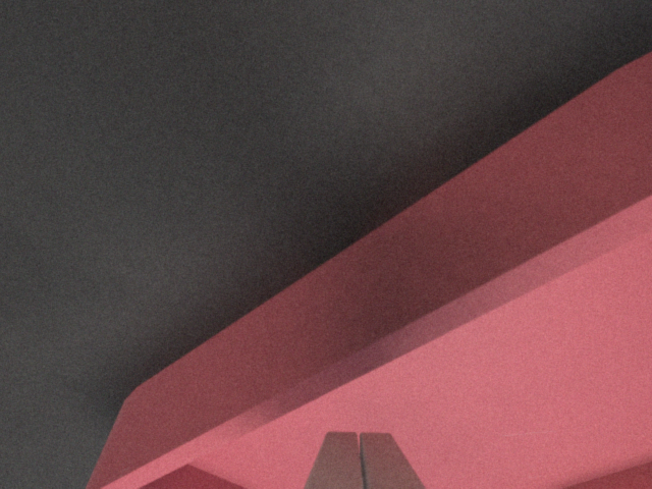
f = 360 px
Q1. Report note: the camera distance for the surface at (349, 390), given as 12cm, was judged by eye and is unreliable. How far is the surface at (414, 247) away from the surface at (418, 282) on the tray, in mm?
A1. Approximately 9 mm.

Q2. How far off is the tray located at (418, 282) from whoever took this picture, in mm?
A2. Approximately 60 mm.

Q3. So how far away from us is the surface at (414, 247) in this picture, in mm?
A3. Approximately 66 mm.

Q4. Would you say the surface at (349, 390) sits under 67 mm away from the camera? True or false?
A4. False.

